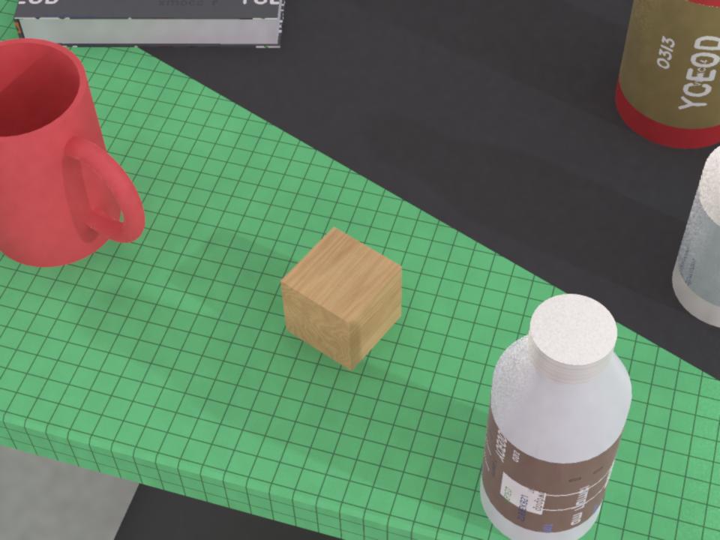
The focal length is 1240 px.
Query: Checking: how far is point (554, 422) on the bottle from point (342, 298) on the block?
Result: Around 13.6 centimeters.
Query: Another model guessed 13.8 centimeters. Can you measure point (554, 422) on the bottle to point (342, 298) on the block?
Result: Around 13.6 centimeters.
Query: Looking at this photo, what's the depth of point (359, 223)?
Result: Around 62.2 centimeters.
